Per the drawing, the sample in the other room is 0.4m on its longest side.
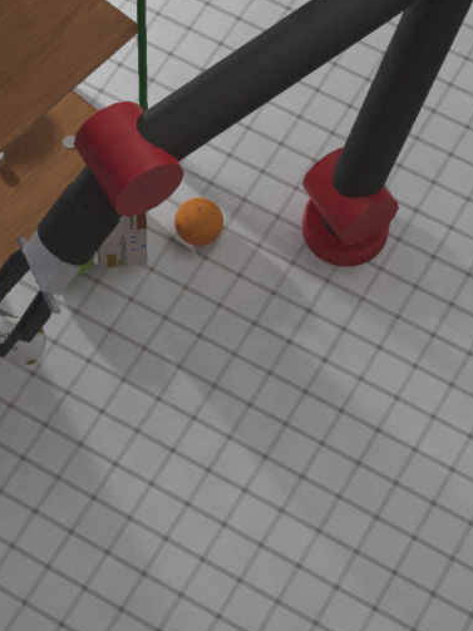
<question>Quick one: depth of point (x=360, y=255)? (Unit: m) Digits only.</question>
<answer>2.5</answer>
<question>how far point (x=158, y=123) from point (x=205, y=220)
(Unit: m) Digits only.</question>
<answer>0.4</answer>
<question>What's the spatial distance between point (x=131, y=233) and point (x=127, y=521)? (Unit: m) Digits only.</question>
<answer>0.4</answer>
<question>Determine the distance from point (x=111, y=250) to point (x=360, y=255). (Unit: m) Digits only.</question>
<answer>0.3</answer>
